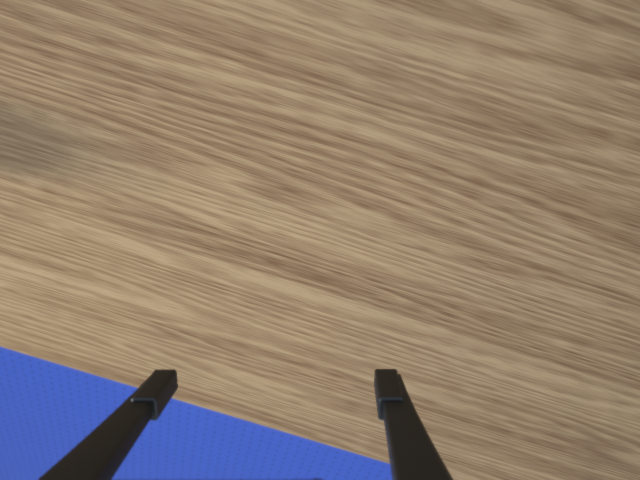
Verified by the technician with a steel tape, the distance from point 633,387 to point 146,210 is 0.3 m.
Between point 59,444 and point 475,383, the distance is 2.45 m.
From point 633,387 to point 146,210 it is 0.3 m.
